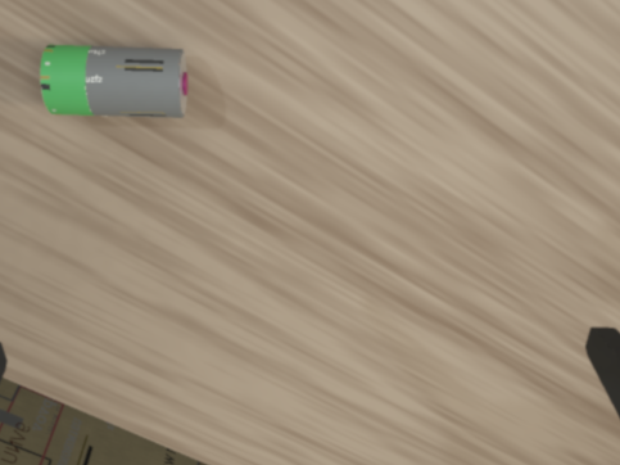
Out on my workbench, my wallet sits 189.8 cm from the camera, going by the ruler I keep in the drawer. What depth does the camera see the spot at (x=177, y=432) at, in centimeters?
34.7 cm
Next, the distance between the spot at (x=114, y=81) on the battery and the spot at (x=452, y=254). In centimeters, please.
17.1 cm
